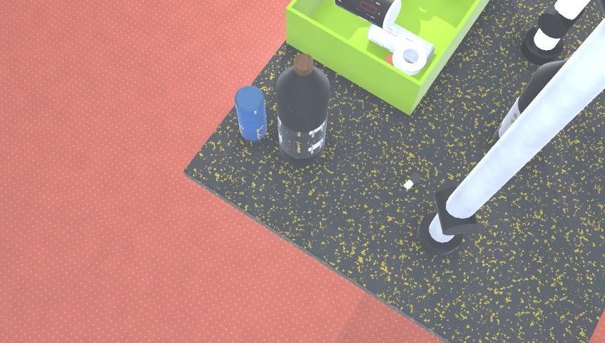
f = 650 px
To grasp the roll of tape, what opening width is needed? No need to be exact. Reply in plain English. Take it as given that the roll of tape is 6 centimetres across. It's 6 centimetres.
